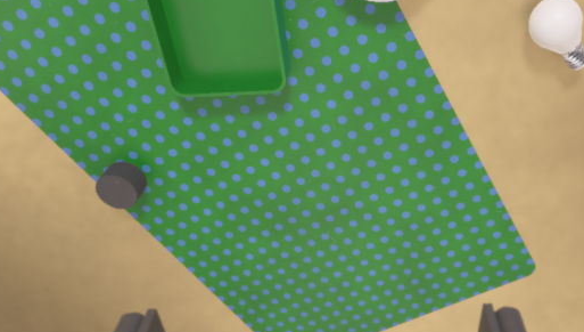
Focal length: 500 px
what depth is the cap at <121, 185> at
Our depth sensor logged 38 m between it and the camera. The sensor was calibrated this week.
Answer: I think there's been a mix-up: it looks like 37.5 centimeters, not 38 m.
